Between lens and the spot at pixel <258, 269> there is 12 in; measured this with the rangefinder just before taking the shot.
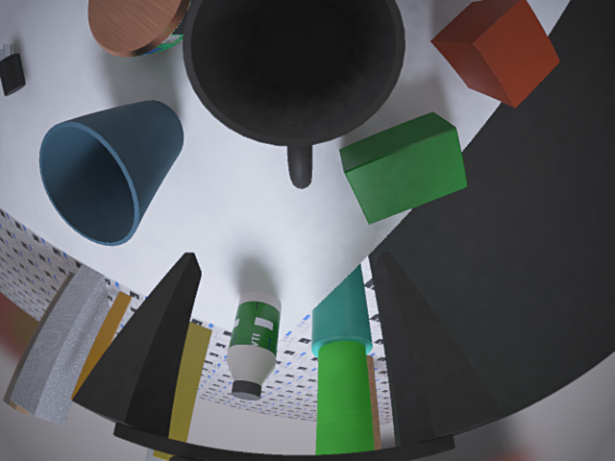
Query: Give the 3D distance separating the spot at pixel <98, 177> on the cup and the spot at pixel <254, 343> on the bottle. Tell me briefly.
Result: 9 in
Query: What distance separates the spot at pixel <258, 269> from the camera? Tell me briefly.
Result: Based on your figure, 12 in.
